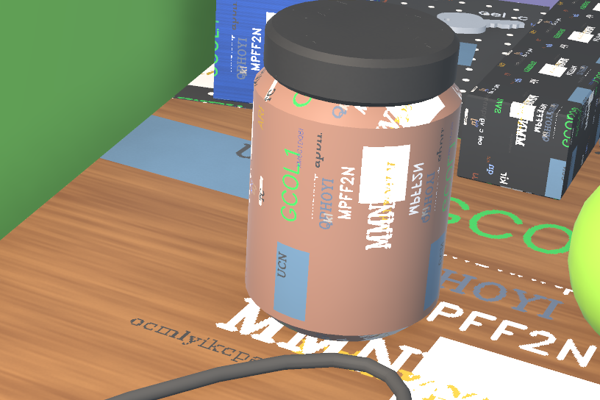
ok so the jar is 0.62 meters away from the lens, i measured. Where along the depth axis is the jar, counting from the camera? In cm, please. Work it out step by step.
Depth = 62.0 cm (from the question)
No estimate is needed, so the answer is 62.0 cm.
